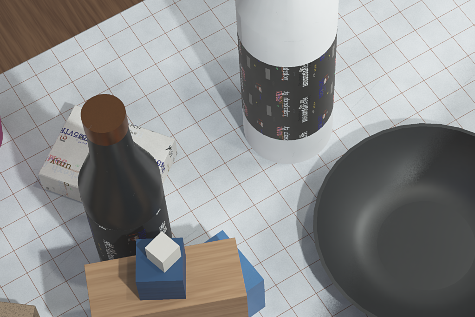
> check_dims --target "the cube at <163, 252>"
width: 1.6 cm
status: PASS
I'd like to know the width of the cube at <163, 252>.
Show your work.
Real size = 1.6 cm (given)
Answer: 1.6 cm
